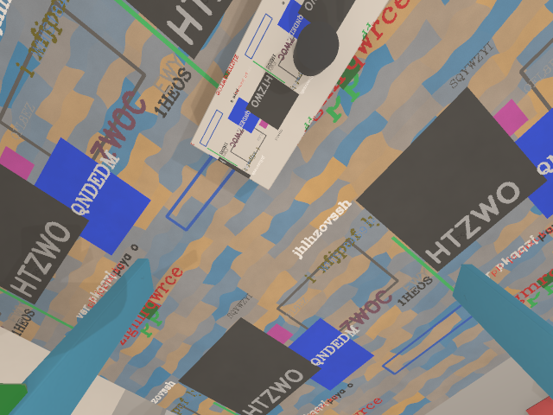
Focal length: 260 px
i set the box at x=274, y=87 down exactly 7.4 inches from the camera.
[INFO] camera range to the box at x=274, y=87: 7.4 inches
